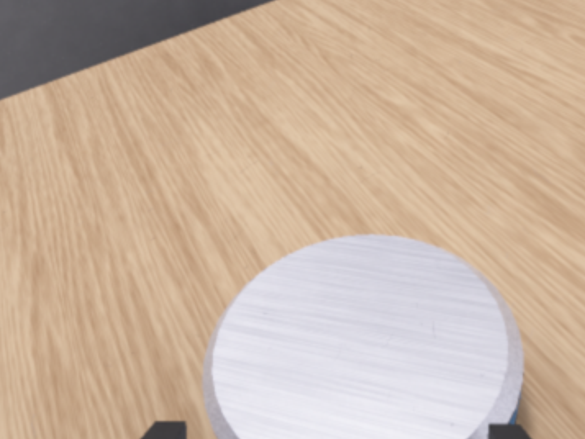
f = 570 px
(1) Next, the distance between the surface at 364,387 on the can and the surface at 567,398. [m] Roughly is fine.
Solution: 0.07 metres
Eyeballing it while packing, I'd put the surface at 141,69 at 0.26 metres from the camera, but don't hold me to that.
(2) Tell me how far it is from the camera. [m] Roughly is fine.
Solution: 0.37 metres
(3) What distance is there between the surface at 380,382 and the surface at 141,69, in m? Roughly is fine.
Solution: 0.3 metres
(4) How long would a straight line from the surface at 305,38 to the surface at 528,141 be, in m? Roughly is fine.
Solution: 0.17 metres
